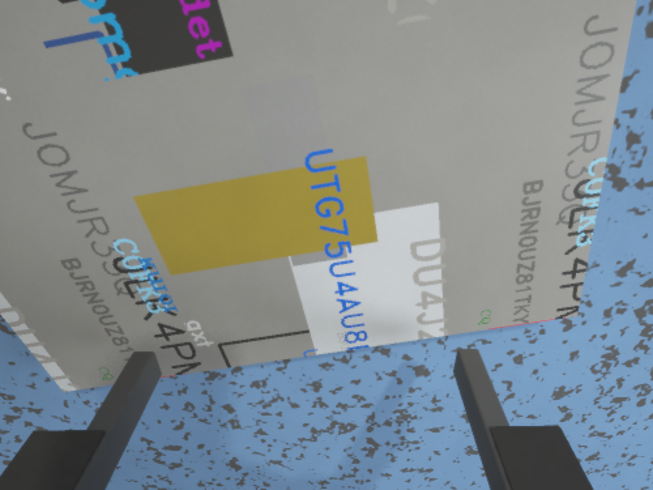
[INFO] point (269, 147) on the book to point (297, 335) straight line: 6 cm
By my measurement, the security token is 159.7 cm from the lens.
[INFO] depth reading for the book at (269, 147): 10 cm
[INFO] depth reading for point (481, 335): 14.5 cm
